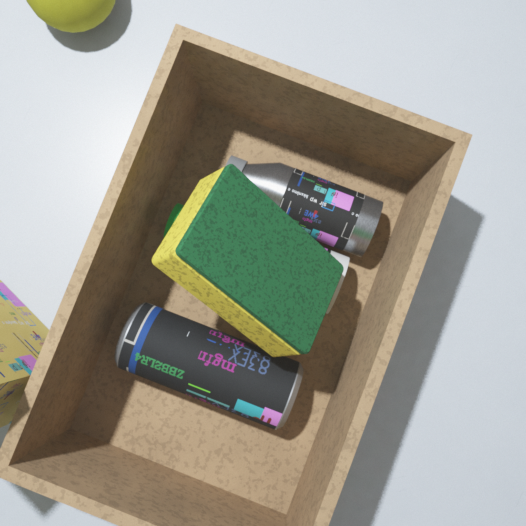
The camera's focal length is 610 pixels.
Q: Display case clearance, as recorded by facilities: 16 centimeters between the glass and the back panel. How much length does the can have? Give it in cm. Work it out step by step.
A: Depth ≈ 43.6 cm
Edges: (122, 330), (295, 399)
Apparent size = √((295 - 122)² + (399 - 330)²) = 186 px
Physical size = depth · apparent size / focal length = 43.6 · 186 / 610 = 13.3 cm
